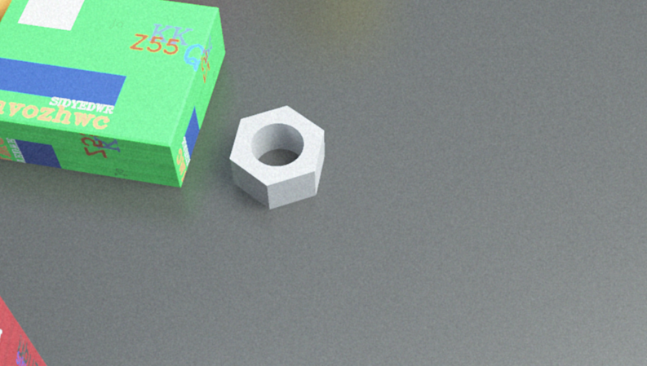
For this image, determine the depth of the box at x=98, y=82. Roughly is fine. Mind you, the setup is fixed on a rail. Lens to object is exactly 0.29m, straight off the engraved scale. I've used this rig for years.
0.29m
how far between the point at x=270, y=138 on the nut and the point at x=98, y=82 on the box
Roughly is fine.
0.06m
